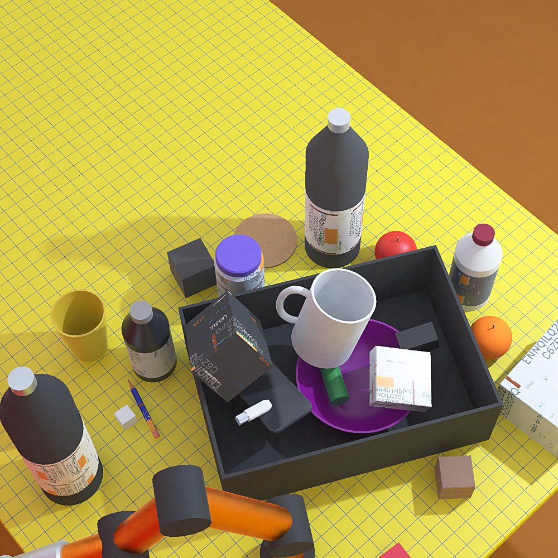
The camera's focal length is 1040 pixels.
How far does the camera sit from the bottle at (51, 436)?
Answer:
1.23m.
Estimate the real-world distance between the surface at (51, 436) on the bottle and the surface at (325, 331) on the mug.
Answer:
0.38m.
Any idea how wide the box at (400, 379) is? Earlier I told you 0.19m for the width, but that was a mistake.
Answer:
0.08m.
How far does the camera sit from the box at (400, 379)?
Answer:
1.41m.
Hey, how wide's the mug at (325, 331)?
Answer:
0.13m.
